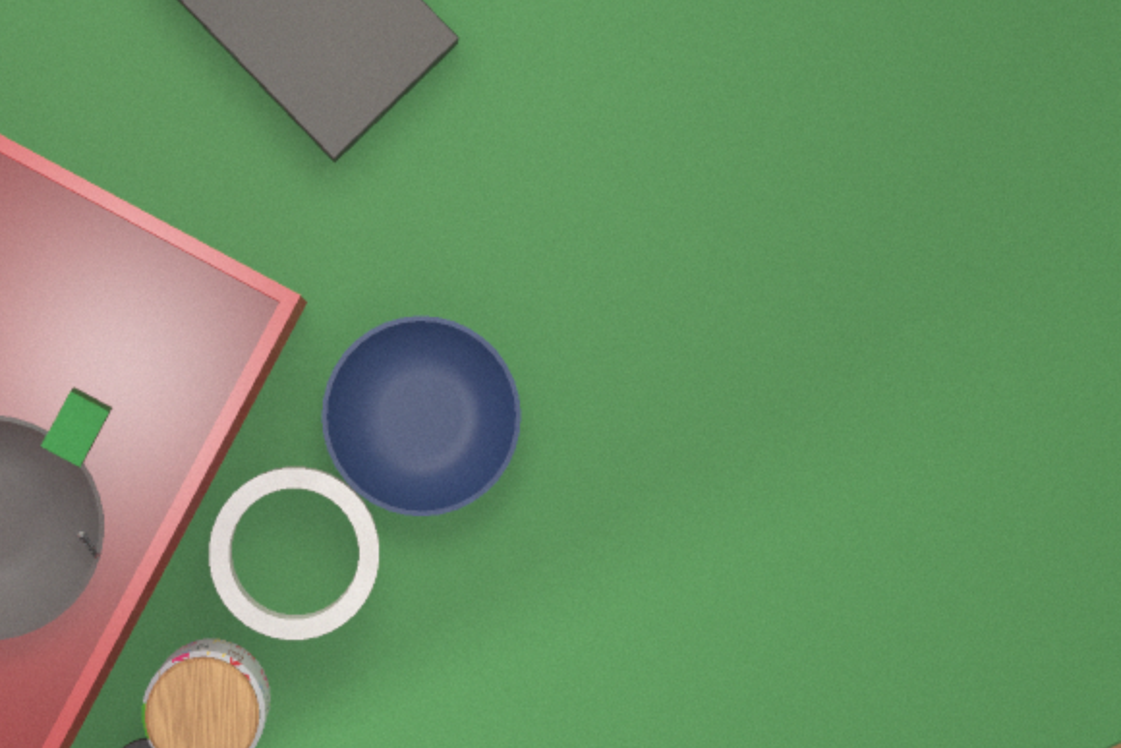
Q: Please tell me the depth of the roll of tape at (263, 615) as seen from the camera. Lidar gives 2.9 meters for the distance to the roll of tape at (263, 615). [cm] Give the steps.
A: Depth ~ 290.0 cm (from the question)
So the depth is 290.0 cm.
